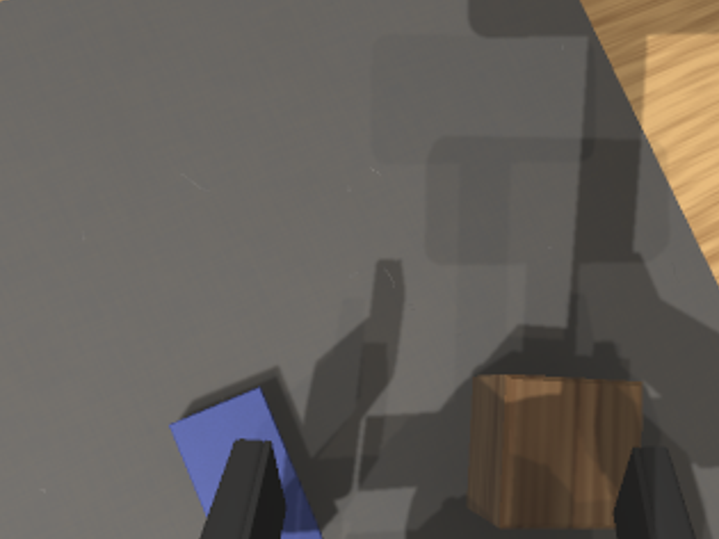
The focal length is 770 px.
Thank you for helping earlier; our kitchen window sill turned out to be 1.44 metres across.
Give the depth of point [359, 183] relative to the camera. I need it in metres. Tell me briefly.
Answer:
Approximately 0.25 metres.
